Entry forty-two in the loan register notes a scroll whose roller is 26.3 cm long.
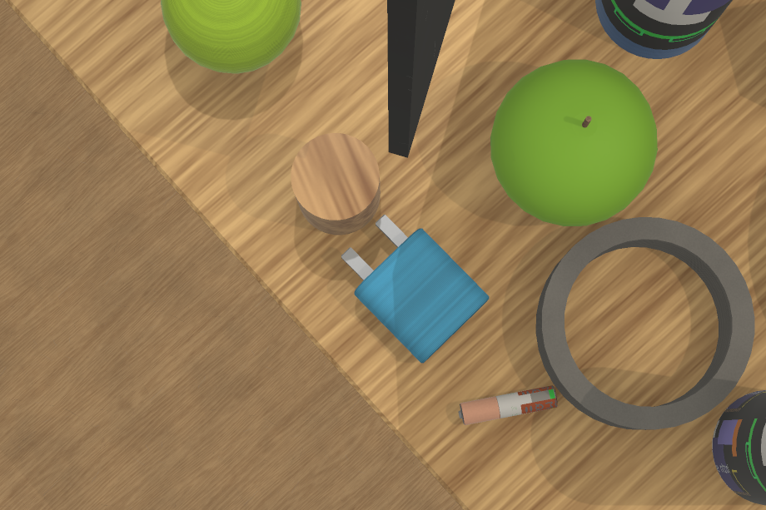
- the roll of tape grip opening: 9.8 cm
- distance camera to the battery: 58.5 cm
